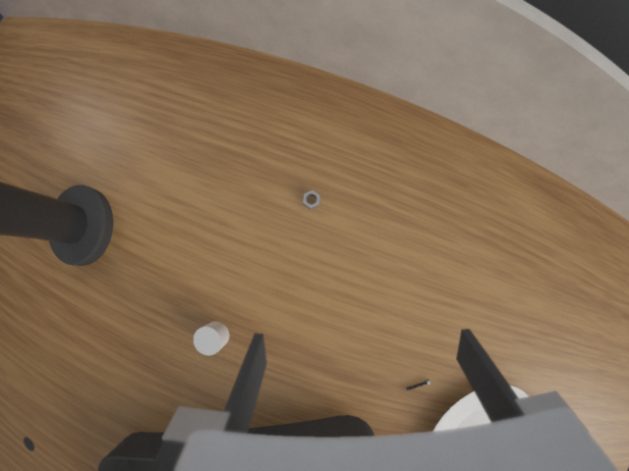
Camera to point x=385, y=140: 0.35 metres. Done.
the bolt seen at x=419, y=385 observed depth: 0.32 metres.
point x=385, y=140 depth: 0.35 metres.
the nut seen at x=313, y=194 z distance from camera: 0.34 metres.
